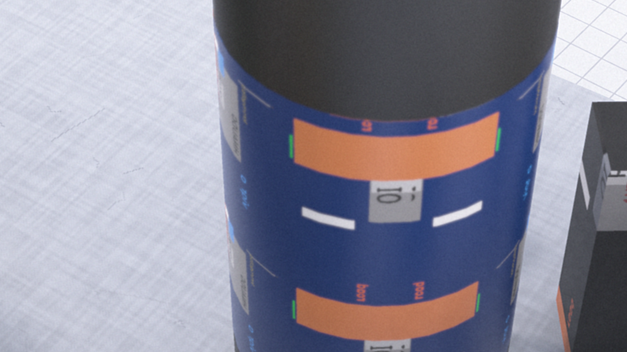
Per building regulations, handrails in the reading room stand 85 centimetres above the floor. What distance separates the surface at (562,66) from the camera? 54.3 centimetres
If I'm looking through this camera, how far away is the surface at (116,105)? 52.7 centimetres
